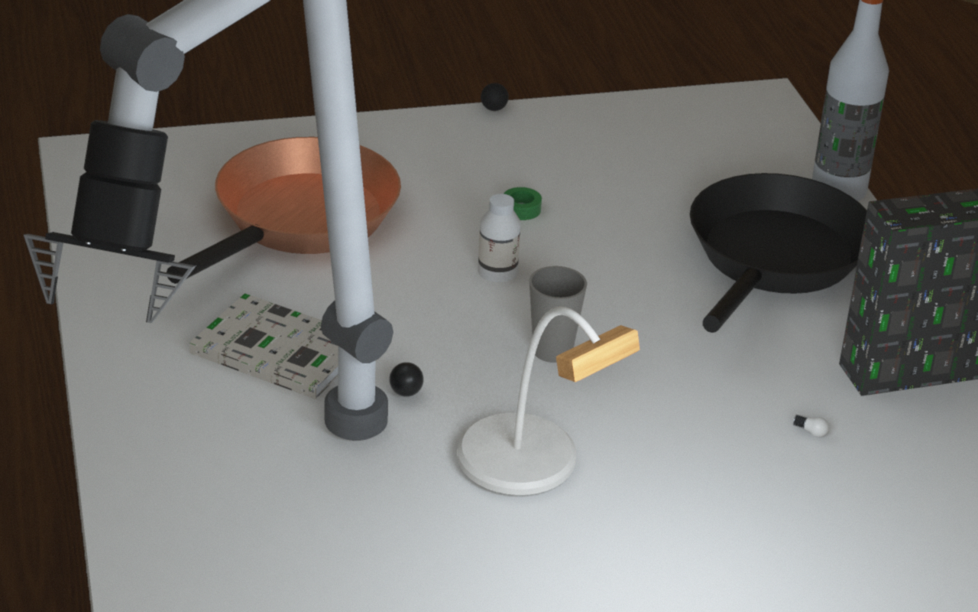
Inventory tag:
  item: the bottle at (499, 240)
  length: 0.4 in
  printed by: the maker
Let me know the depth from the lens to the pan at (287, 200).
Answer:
8.6 ft.
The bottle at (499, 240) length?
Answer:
It looks closer to 0.4 ft, so I'd double-check that 0.4 in.
